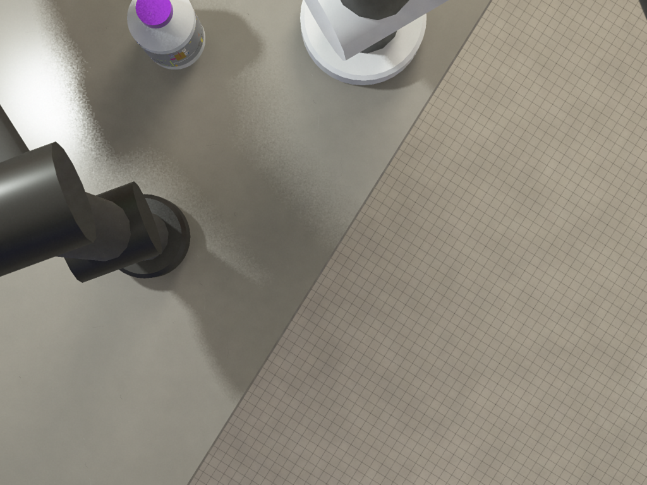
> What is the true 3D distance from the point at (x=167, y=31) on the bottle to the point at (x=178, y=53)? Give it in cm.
4.2
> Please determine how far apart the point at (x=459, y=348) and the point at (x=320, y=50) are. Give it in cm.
84.1
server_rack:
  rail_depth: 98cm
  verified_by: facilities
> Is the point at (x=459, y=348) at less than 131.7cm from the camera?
no
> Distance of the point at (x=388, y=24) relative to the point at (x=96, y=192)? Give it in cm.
34.4
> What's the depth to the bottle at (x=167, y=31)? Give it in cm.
89.7
